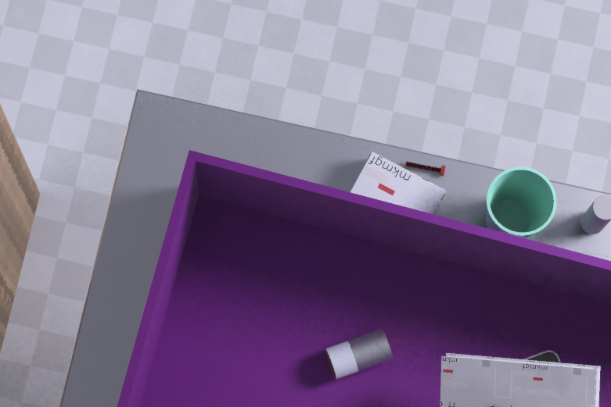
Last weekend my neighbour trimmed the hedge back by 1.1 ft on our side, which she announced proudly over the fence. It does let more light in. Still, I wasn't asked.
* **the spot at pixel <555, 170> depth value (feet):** 10.3
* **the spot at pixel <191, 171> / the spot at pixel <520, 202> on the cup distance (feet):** 1.2
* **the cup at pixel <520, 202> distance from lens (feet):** 7.5
